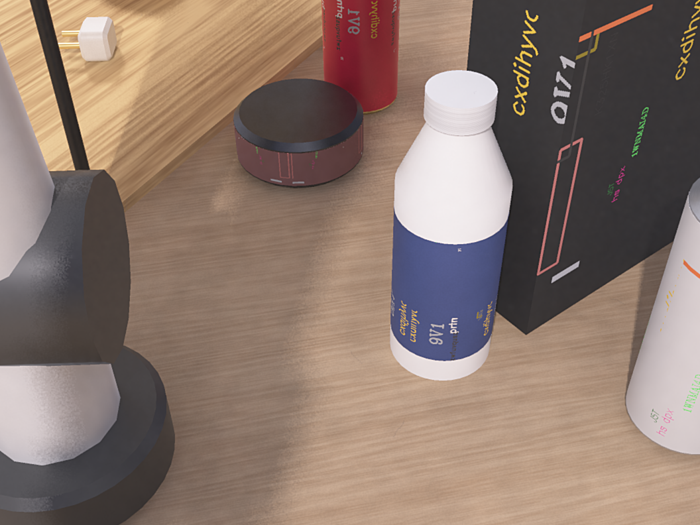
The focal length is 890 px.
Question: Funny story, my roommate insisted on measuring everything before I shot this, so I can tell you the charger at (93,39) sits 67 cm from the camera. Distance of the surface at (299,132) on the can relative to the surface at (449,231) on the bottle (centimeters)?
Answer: 20 cm.

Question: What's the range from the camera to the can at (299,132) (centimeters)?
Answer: 56.4 cm.

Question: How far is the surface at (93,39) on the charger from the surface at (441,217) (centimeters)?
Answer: 39.4 cm.

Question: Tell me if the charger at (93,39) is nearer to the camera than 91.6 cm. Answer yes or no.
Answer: Yes.

